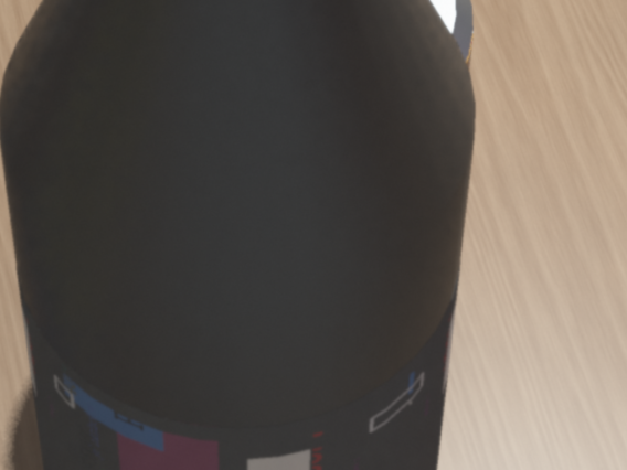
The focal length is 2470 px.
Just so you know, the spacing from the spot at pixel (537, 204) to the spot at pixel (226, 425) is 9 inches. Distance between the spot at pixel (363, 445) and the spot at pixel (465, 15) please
4.9 inches
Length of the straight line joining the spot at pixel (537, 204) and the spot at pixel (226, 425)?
9 inches
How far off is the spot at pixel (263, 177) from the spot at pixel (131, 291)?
1.2 inches
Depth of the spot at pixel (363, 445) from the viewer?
16.4 inches
